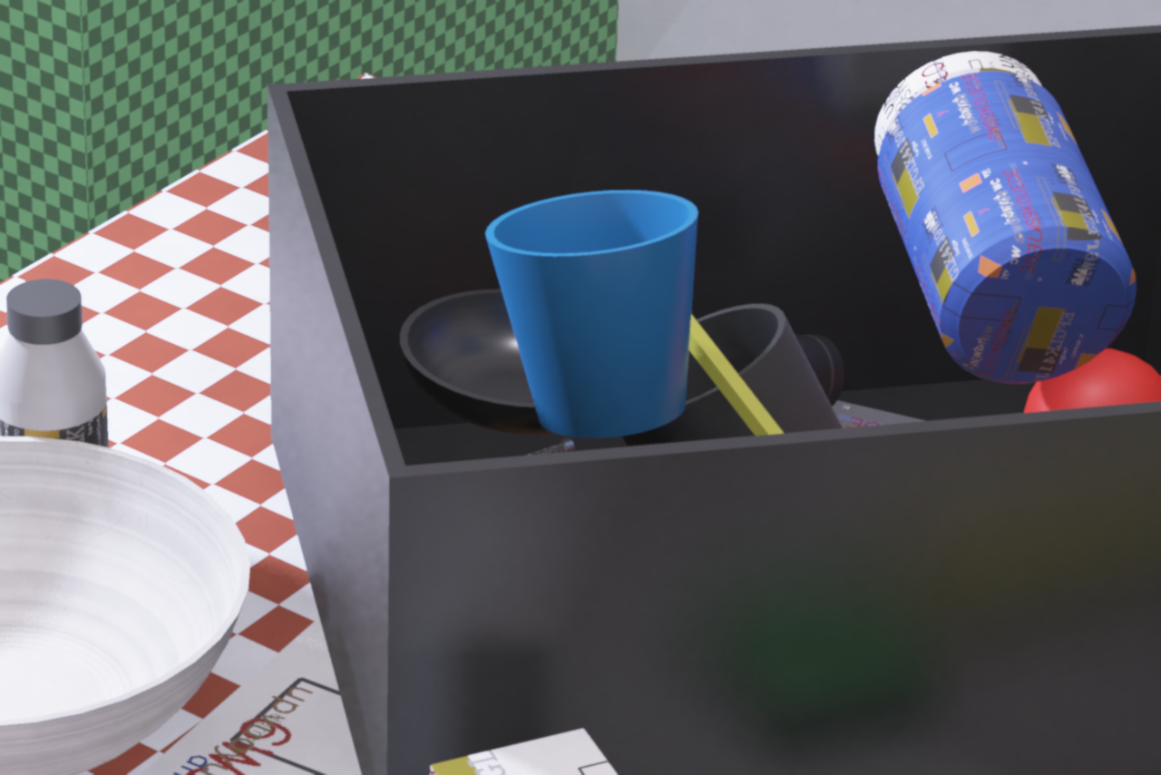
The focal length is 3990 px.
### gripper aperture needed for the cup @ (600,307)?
Close to 0.07m.

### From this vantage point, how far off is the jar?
The camera is 1.56m from the jar.

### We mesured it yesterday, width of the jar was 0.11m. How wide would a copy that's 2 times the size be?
That would be 0.22m.

